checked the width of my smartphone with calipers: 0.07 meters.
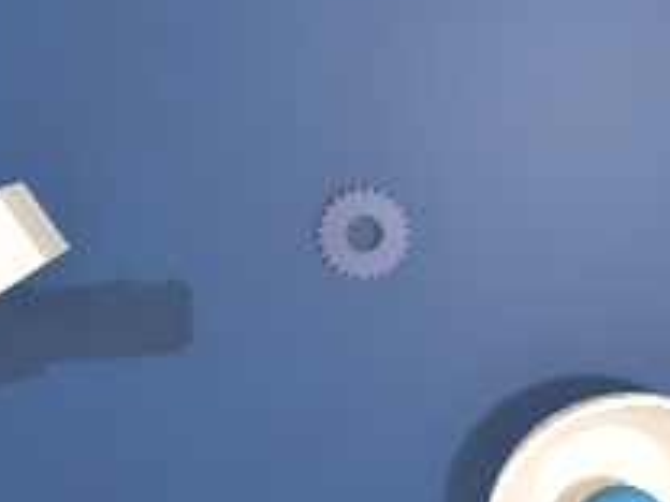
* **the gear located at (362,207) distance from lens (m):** 0.4
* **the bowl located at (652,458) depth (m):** 0.42
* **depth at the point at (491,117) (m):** 0.4
